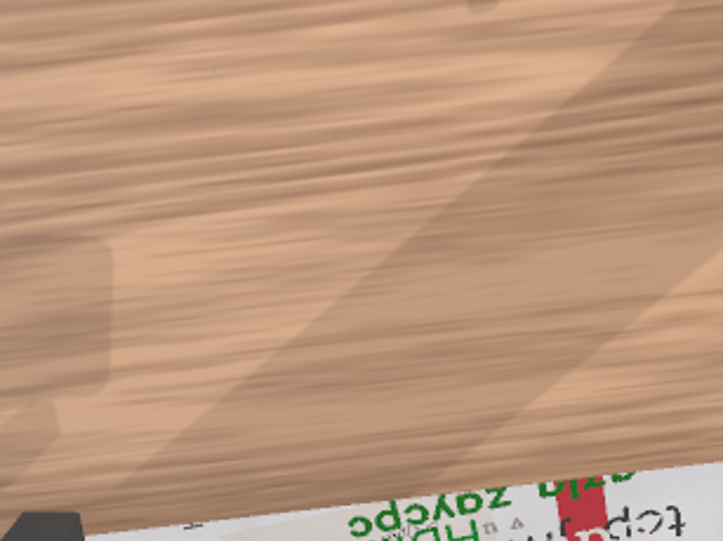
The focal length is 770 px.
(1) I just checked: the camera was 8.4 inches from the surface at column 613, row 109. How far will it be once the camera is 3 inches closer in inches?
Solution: 5.4 inches.
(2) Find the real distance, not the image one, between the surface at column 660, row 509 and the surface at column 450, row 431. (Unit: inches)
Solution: 3.4 inches.
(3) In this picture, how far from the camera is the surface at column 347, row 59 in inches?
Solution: 8.2 inches.
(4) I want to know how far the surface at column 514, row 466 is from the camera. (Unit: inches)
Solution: 10 inches.
